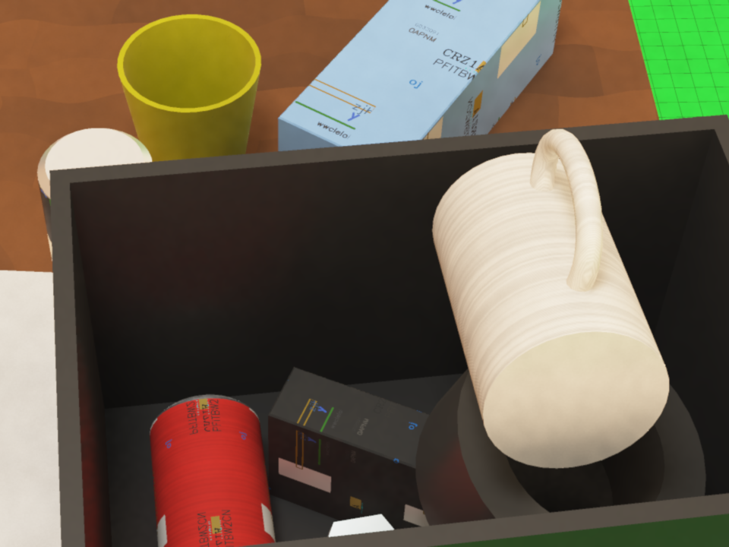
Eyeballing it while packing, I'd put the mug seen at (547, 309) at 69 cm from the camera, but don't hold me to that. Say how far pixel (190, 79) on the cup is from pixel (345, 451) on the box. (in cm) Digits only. 28.2
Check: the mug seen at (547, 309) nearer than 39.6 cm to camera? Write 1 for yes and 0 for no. 0
